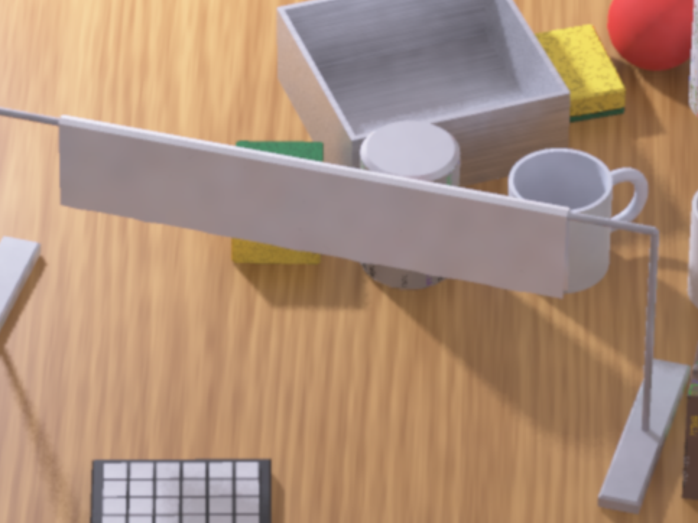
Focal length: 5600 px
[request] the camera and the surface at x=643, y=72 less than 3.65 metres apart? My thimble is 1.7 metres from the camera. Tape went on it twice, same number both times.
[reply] no
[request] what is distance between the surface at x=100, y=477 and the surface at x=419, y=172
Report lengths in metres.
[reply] approximately 0.34 metres
